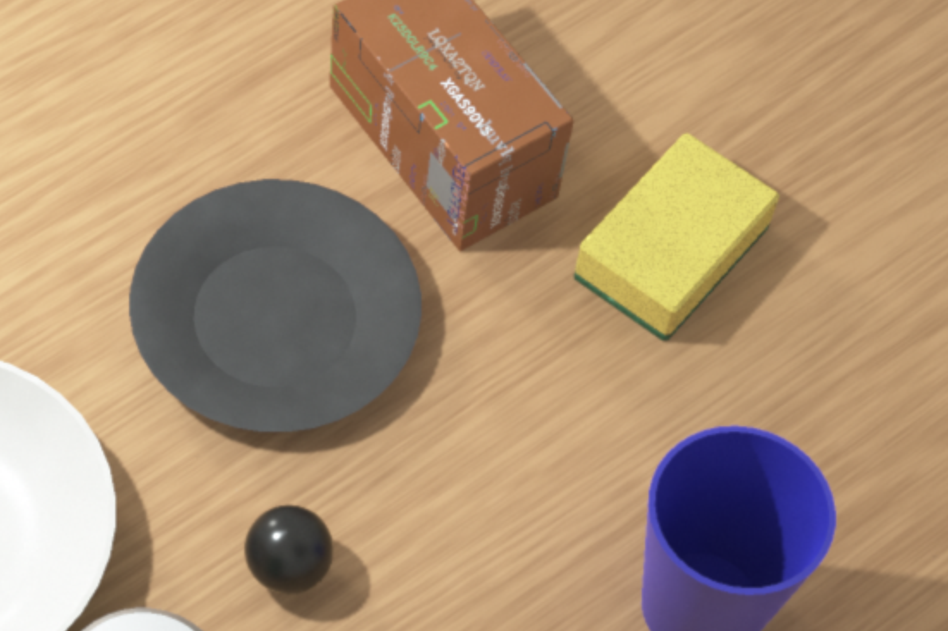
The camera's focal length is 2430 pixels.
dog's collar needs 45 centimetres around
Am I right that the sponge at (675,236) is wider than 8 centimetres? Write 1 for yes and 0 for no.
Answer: 0
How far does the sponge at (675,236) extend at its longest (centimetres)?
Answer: 10 centimetres.
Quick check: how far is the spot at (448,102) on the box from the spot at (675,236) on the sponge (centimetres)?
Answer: 13 centimetres.
